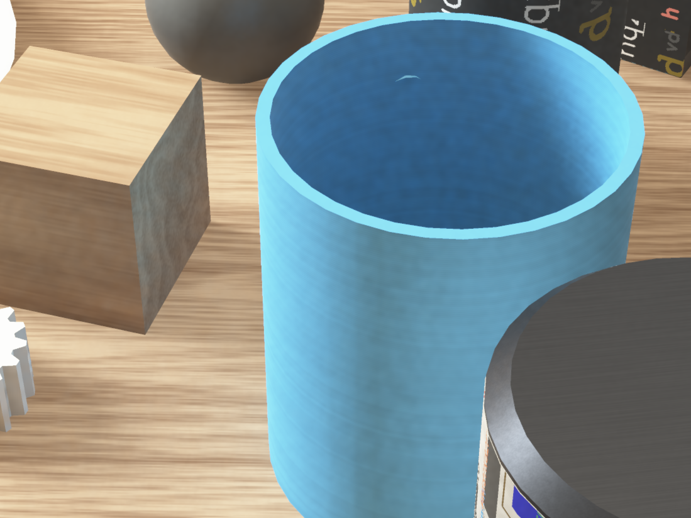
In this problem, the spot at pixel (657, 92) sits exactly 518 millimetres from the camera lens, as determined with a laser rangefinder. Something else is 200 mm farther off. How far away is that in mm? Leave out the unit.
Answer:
718
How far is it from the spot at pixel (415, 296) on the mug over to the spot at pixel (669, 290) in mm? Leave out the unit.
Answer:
58
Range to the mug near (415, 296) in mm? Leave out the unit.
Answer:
319
